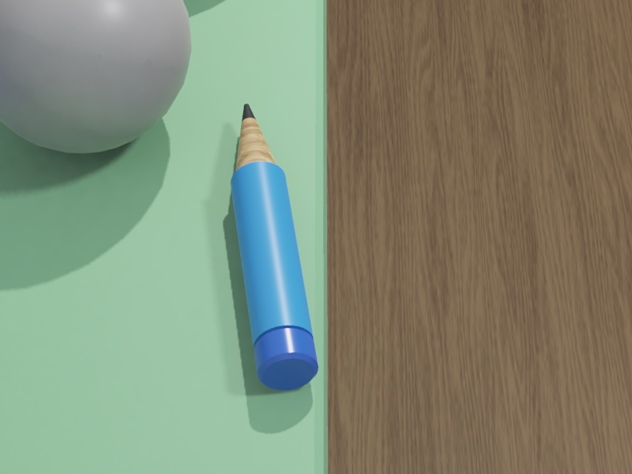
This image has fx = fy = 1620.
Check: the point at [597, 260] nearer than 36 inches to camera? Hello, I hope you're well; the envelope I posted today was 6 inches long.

nope

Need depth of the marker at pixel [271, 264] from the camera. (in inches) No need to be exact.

roughly 15 inches

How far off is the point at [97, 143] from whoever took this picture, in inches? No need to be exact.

roughly 16 inches

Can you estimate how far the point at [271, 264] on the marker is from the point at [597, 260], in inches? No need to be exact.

roughly 33 inches

